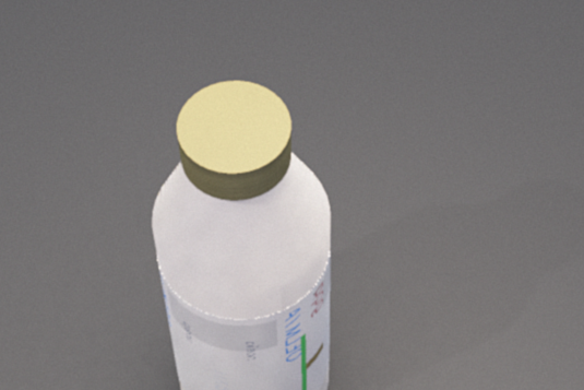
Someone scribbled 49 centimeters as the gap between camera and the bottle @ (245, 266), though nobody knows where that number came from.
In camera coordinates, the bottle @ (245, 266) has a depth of 41 centimeters.
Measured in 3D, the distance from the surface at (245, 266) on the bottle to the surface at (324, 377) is 10 centimeters.
